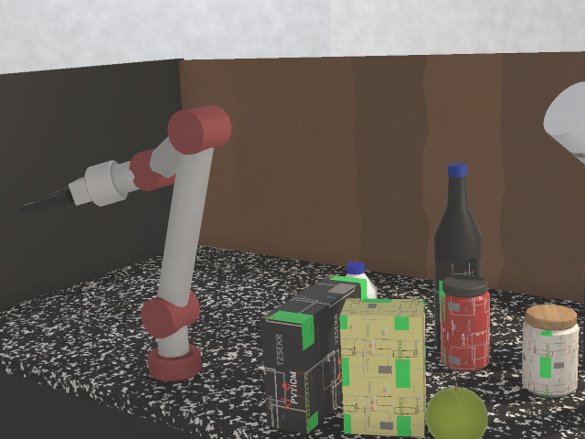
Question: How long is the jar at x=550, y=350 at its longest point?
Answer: Approximately 129 mm

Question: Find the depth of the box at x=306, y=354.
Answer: Approximately 1108 mm

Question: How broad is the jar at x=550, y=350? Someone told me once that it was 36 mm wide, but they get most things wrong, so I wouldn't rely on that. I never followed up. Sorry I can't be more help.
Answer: Approximately 74 mm

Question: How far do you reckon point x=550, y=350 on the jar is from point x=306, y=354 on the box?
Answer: Approximately 346 mm

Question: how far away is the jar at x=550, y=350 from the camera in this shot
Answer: Approximately 1177 mm

